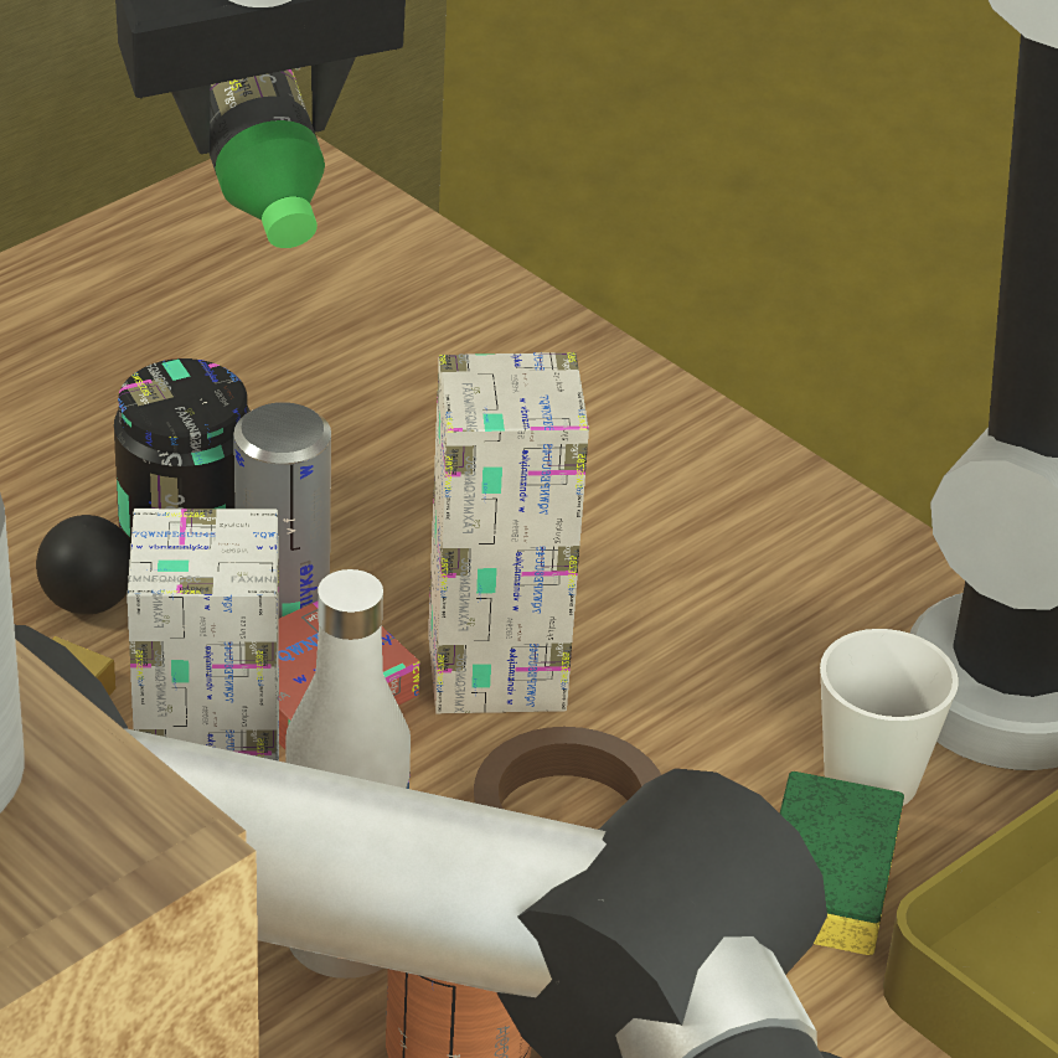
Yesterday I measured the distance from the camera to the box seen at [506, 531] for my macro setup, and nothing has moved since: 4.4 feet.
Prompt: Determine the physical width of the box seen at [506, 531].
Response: 0.2 feet

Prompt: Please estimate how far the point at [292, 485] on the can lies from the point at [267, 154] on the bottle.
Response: 0.6 feet

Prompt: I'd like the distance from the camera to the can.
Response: 4.6 feet

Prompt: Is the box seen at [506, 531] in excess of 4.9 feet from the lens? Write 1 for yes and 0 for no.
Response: 0

